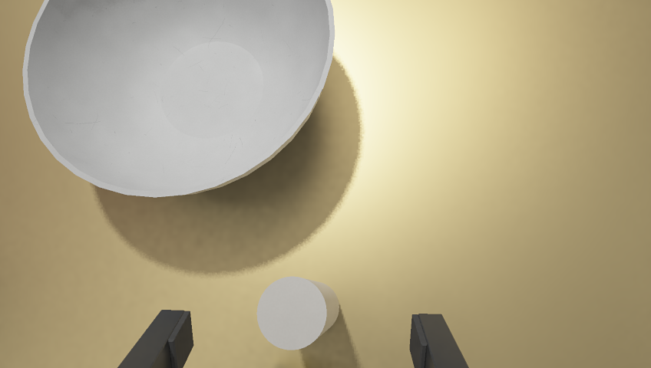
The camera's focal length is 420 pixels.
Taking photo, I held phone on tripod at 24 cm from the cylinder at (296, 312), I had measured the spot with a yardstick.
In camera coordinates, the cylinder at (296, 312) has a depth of 24 cm.
